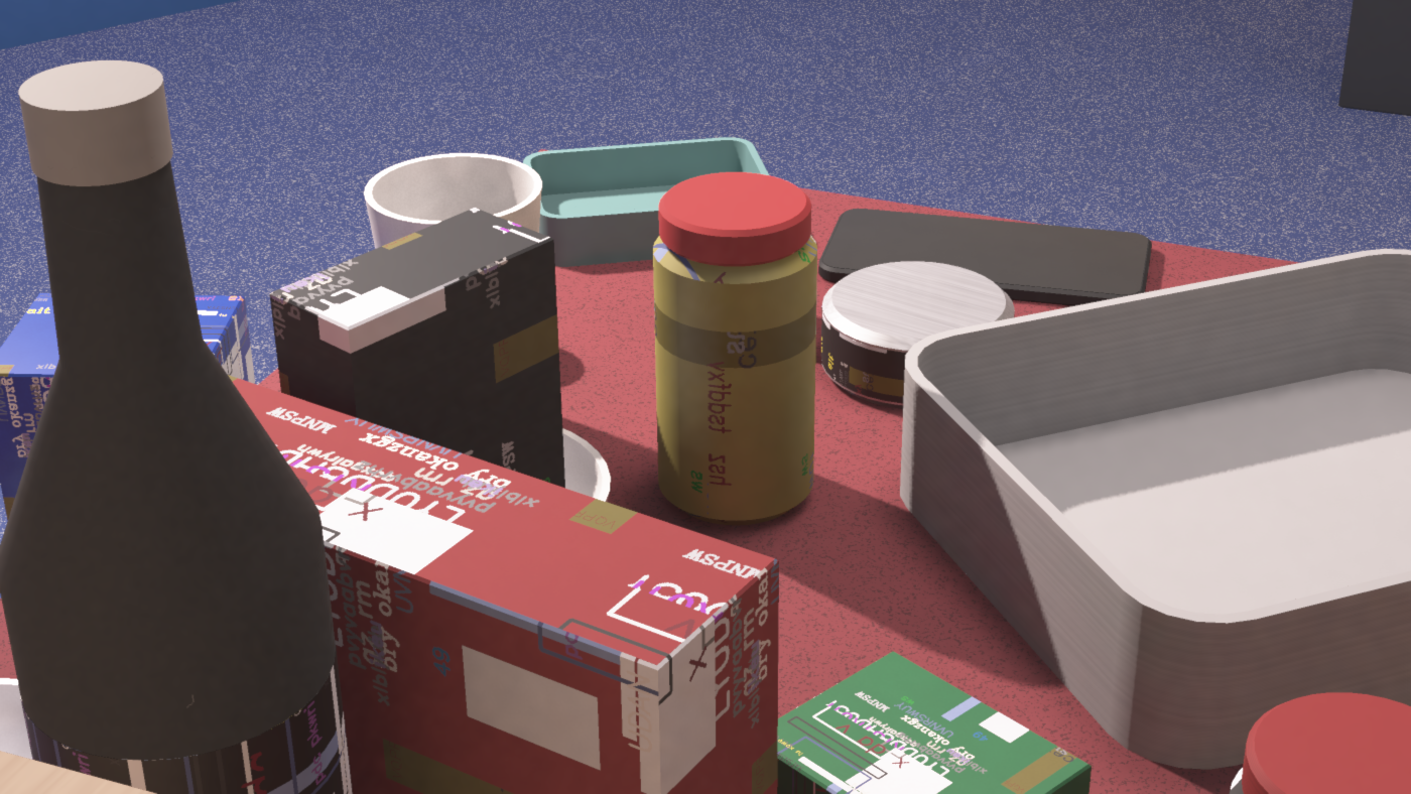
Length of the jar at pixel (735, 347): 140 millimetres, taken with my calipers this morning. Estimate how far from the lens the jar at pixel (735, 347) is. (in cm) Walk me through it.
Actual size = 14.0 cm, as given
Endpoints: (735, 172), (735, 524)
Size in the image = 524 - 172 = 352 px
Focal length: about 2200 px
Depth = focal length * actual size / size in the image = 2200 * 14.0 / 352 = 87.5 cm
